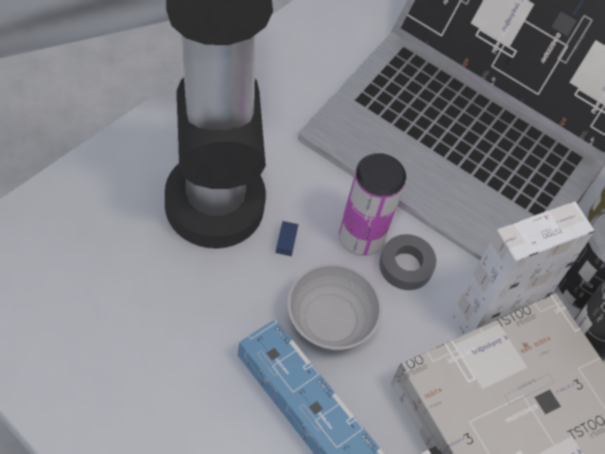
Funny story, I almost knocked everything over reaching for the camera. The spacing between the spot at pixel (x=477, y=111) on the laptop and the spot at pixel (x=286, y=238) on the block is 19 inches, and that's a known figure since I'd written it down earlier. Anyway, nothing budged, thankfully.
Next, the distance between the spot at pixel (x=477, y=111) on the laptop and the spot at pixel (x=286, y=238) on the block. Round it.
19 inches, as you mentioned.
